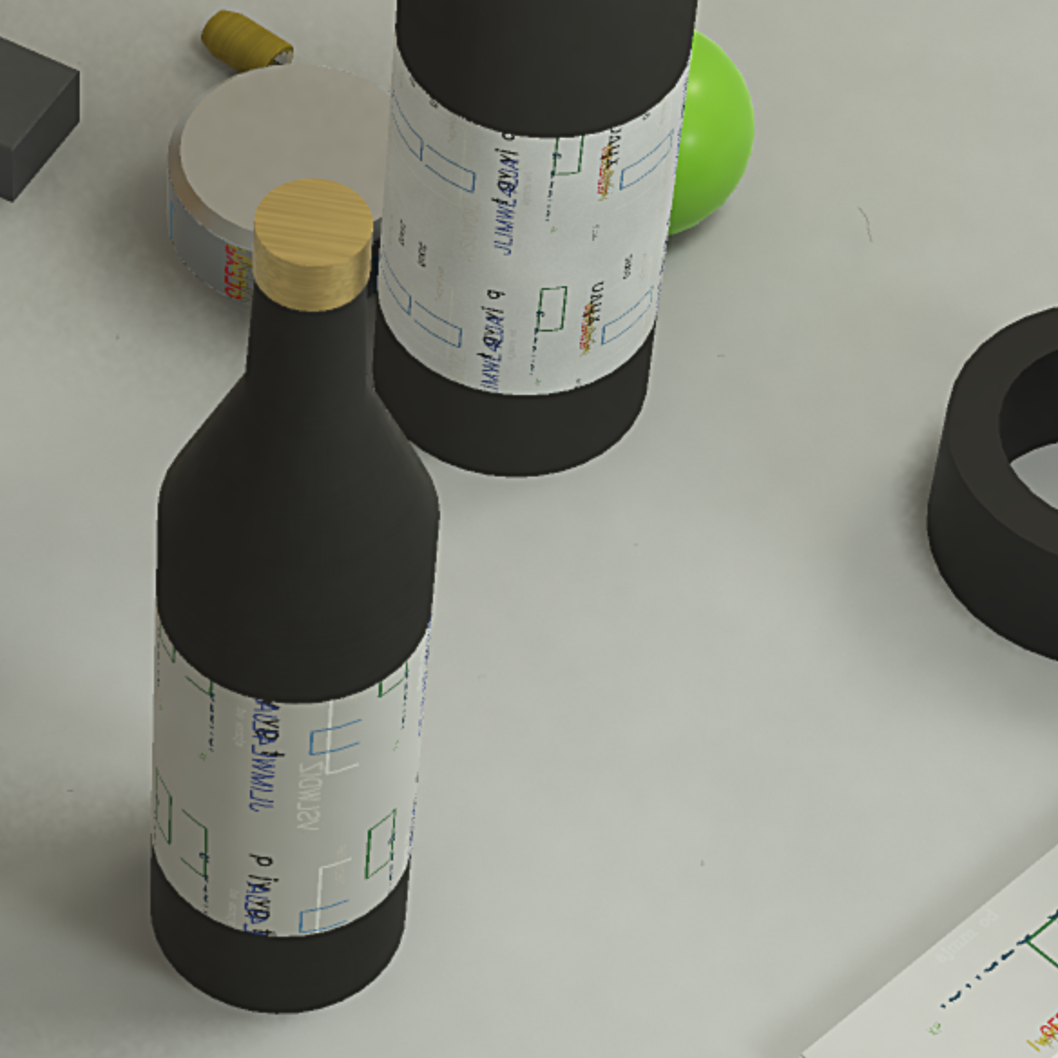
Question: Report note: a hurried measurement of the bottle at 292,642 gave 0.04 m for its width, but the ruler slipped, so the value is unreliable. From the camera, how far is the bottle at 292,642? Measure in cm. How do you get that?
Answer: Physical size ≈ 7.4 cm
Edges: (156, 590), (431, 601)
Size in the image = √((431 - 156)² + (601 - 590)²) = 275 px
Focal length ≈ 5340 px
Depth = focal length · physical size / size in the image = 5340 · 7.4 / 275 = 143.7 cm
